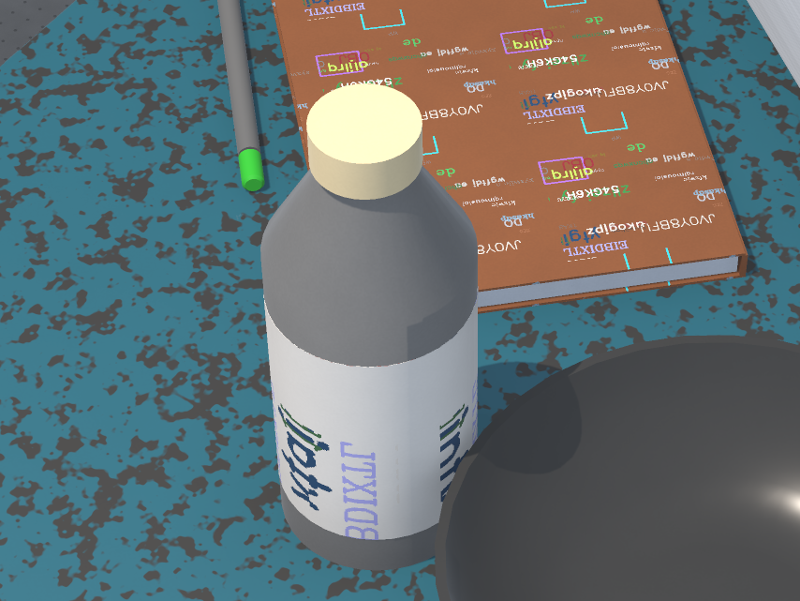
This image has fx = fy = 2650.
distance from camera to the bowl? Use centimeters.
78.3 centimetres.

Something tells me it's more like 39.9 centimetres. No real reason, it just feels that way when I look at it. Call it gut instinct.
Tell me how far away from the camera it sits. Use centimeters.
78.3 centimetres.

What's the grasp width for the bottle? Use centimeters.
5.8 centimetres.

